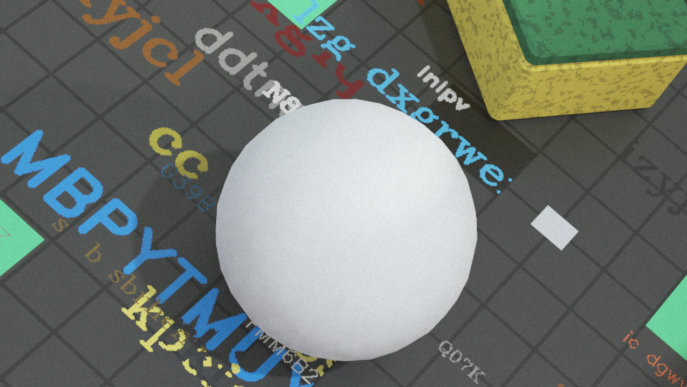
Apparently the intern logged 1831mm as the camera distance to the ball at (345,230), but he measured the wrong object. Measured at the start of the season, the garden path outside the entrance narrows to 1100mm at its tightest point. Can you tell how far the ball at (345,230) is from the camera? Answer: 380mm
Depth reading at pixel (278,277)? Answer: 387mm
